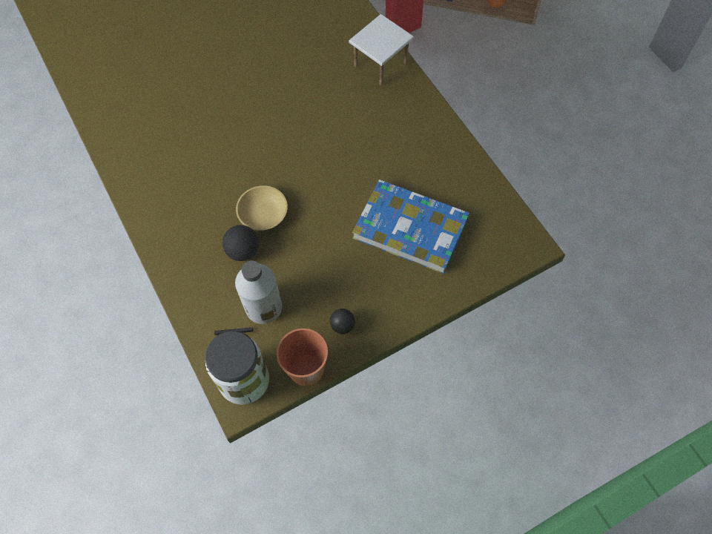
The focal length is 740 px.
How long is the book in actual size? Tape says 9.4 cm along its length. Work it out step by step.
Actual size ≈ 9.4 cm (from the question)
No estimate is needed, so the answer is 9.4 cm.
